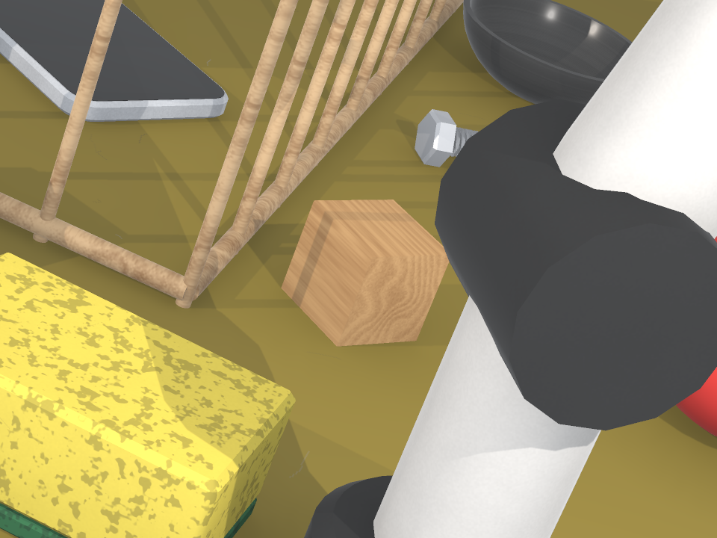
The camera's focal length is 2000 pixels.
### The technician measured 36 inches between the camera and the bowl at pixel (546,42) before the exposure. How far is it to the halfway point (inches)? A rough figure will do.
18 inches.

